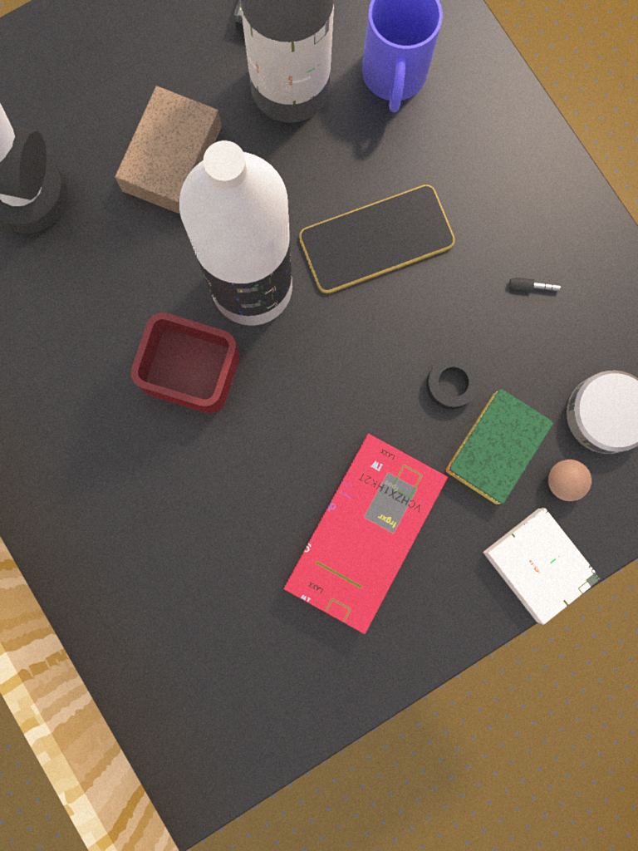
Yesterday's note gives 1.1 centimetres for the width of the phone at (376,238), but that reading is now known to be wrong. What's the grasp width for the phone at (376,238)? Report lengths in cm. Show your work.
Depth ≈ 91.0 cm
Opposite edges: (365, 206), (388, 271)
Span in pixels = √((388 − 365)² + (271 − 206)²) = 69 px
Focal length ≈ 840 px
True span = depth × span in pixels / focal length = 91.0 × 69 / 840 = 7.5 cm
